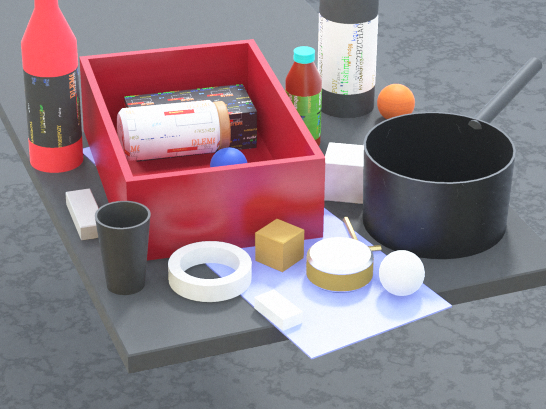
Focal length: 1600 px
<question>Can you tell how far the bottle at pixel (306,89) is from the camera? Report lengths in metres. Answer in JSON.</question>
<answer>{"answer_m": 2.29}</answer>
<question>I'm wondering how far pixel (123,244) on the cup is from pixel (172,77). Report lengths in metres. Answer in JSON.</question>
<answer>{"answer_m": 0.47}</answer>
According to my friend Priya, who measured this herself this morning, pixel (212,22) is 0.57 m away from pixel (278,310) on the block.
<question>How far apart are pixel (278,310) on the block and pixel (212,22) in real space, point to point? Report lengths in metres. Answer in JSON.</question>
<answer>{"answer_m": 0.57}</answer>
